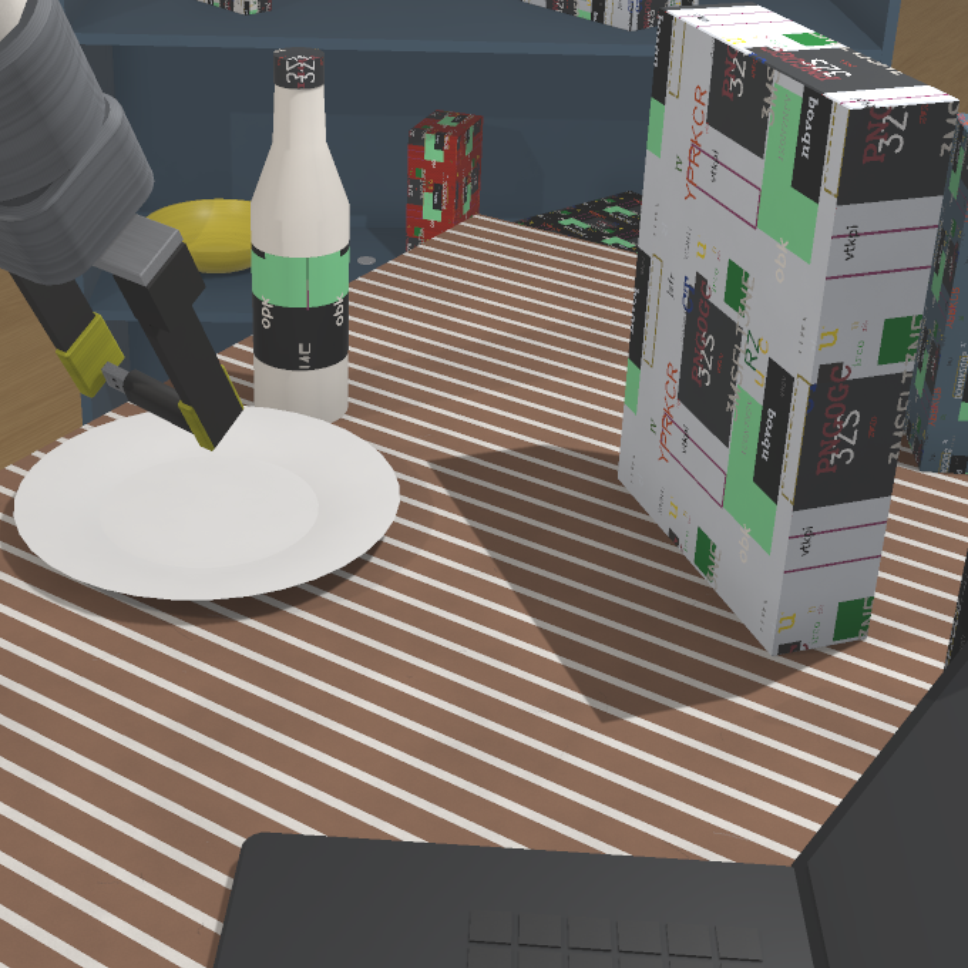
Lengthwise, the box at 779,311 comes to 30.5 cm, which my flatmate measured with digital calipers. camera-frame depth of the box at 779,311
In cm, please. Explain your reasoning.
Physical span = 30.5 cm (your figure)
Edge pixels: (756, 638), (811, 30)
Span in the image = √((811 - 756)² + (638 - 30)²) = 610 px
Focal length ≈ 1620 px
Distance from the camera = focal length · physical span / span in the image = 1620 · 30.5 / 610 = 81.0 cm
